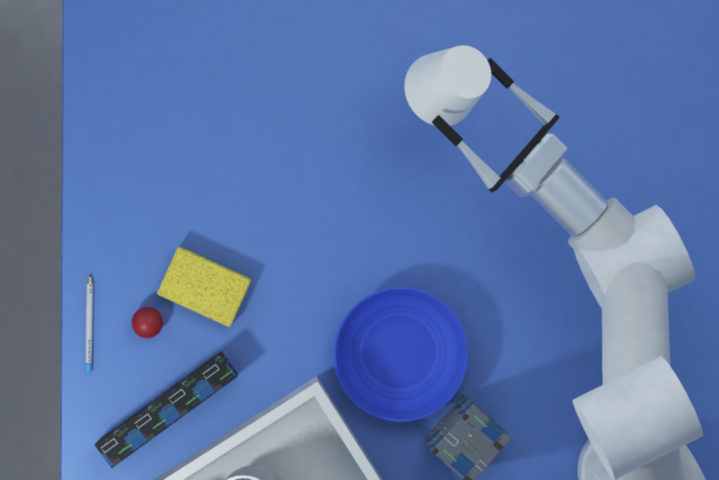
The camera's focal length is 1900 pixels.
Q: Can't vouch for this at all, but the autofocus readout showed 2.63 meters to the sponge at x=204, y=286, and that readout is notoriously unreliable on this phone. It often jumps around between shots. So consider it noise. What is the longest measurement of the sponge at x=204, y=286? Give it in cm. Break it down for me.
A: Depth ≈ 236.5 cm
Edge pixels: (167, 269), (240, 303)
Size in the image = √((240 - 167)² + (303 - 269)²) = 81 px
Actual size = depth · size in the image / focal length = 236.5 · 81 / 1900 = 10.1 cm
